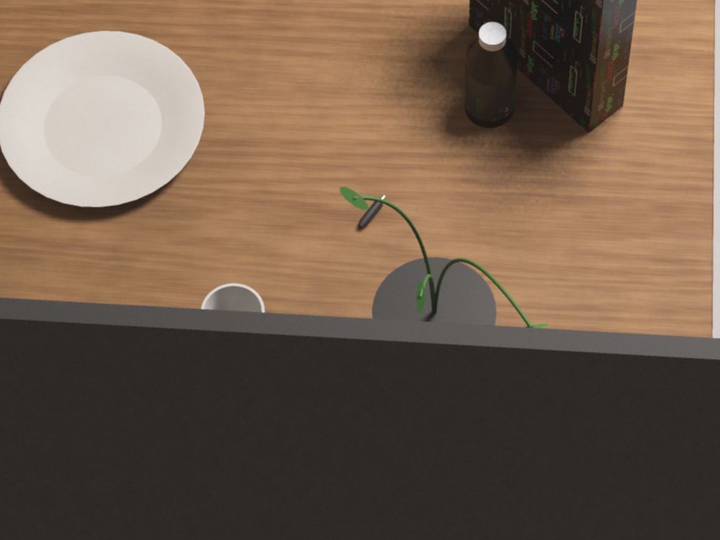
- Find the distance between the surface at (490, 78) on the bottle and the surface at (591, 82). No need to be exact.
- Just about 11 centimetres.
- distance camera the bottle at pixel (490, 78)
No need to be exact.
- Around 271 centimetres.
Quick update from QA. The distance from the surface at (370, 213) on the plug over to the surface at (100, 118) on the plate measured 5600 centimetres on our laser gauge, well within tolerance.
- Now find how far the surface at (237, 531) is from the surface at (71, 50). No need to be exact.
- Approximately 70 centimetres.
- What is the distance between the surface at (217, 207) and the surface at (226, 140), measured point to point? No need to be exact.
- 9 centimetres or so.
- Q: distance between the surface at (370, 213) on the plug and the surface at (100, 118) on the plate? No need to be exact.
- I think there's been a mix-up: it looks like 34 centimetres, not 5600 centimetres.
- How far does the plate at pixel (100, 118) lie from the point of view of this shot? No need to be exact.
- It's about 282 centimetres away.
